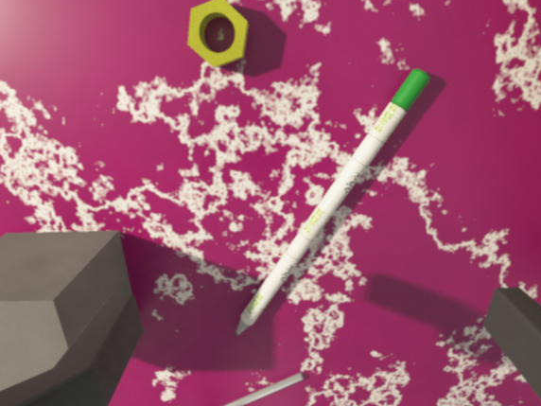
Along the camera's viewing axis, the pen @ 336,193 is 14.3 centimeters out.
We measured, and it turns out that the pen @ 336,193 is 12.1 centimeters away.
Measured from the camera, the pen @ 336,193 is 12.1 centimeters away.
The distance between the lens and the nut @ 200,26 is 10 centimeters.
